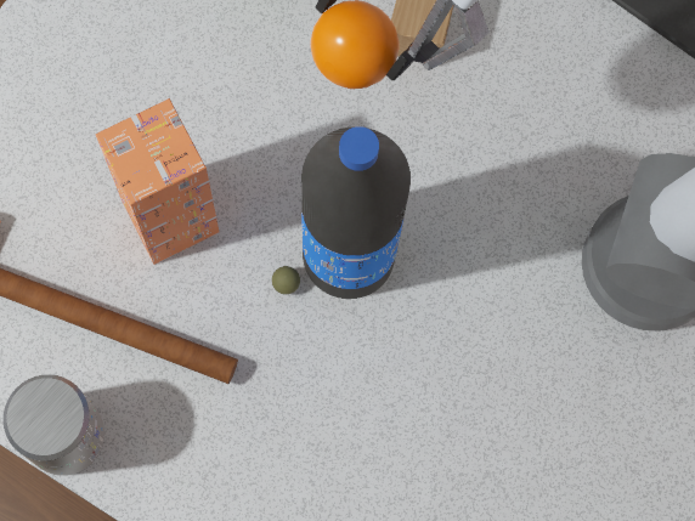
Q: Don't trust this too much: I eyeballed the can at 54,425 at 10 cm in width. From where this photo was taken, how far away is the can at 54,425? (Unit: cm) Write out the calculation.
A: Real size ≈ 7.2 cm
Opposite edges: (23, 455), (84, 394)
Size in the image = sqrt((84 - 23)^2 + (455 - 394)^2) = 86 px
Focal length ≈ 1500 px
Distance = focal length * real size / size in the image = 1500 * 7.2 / 86 = 125.6 cm
